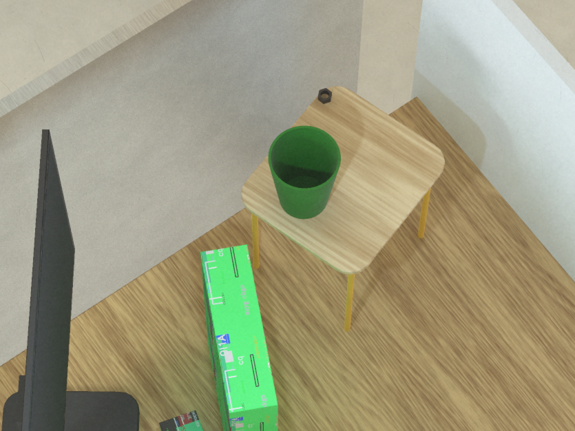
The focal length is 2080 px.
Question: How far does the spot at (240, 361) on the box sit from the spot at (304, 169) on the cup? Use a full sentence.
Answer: The direct distance between the spot at (304, 169) on the cup and the spot at (240, 361) on the box works out to 28 cm.

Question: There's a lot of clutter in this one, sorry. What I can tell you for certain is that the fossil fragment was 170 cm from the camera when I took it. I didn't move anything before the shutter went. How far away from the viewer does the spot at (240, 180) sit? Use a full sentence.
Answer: Along the camera's viewing axis, the spot at (240, 180) is 305 cm out.

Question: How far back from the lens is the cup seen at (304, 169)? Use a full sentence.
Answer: The camera is separated from the cup seen at (304, 169) by 249 cm.

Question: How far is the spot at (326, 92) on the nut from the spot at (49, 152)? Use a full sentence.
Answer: The straight-line distance between the spot at (326, 92) on the nut and the spot at (49, 152) is 41 cm.

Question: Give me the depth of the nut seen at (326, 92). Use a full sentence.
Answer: The z-distance from the camera to the nut seen at (326, 92) is 255 cm.

